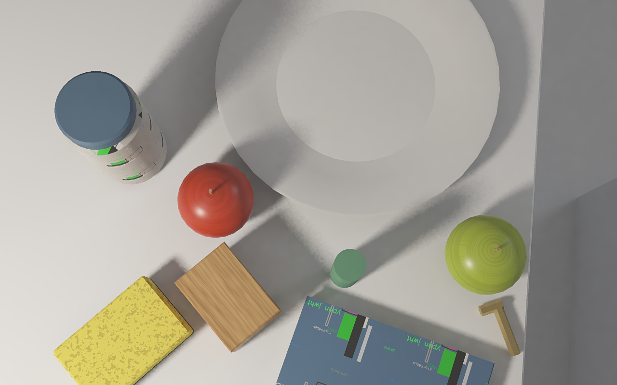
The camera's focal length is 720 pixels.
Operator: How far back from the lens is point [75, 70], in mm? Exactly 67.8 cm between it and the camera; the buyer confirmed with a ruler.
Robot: 678 mm
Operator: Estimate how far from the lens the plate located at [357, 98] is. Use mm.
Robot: ~672 mm
